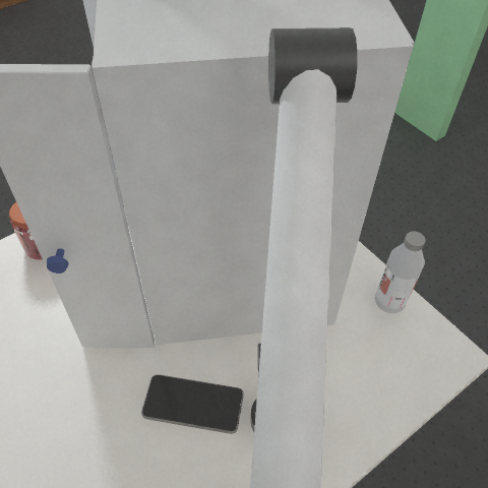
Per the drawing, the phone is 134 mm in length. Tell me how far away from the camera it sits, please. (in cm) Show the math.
True size ≈ 13.4 cm (from the question)
Edges: (147, 396), (240, 411)
Size in pixels = √((240 - 147)² + (411 - 396)²) = 94 px
Focal length ≈ 550 px
Distance = focal length × true size / size in pixels = 550 × 13.4 / 94 = 78.4 cm
